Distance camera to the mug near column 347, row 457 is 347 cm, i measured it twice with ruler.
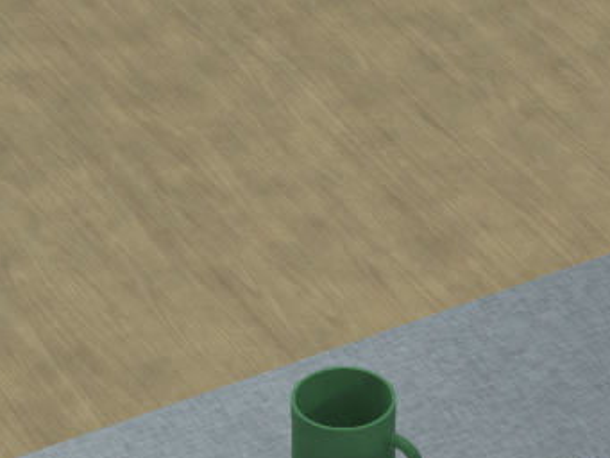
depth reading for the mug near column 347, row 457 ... 347 cm
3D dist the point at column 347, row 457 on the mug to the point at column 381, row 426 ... 4 cm
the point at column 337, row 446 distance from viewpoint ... 346 cm
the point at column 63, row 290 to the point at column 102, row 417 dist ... 31 cm
